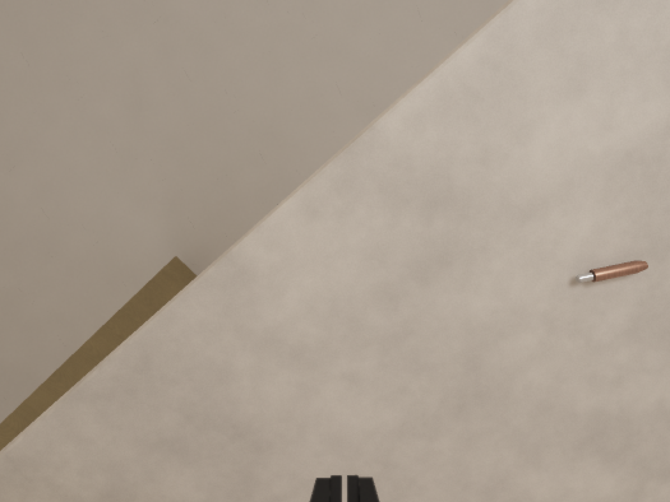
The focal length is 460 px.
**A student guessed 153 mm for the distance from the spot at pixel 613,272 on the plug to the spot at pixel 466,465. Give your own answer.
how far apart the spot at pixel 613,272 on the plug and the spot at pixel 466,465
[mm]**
roughly 184 mm

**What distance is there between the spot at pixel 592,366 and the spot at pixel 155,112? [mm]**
roughly 1106 mm

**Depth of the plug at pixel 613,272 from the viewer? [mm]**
roughly 303 mm

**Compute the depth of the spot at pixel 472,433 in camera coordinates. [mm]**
roughly 346 mm

